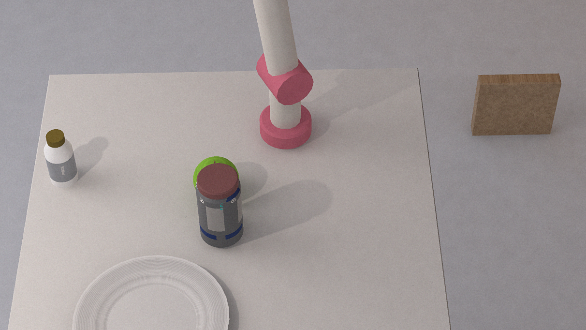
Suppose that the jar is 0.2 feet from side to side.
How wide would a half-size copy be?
0.1 feet.

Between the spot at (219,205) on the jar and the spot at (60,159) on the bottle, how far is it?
0.9 feet.

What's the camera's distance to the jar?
5.5 feet.

